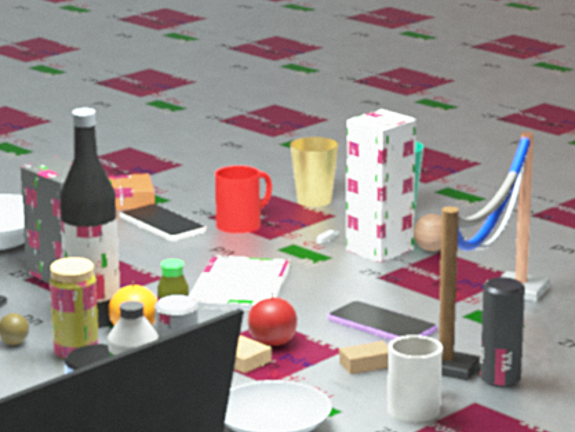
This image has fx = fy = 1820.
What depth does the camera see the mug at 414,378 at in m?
About 2.22m
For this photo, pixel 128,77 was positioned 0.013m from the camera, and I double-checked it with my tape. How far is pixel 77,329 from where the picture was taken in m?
About 2.39m
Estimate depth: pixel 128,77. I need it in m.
It looks closer to 3.69m, so I'd double-check that 0.013m.
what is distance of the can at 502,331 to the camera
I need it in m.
About 2.3m
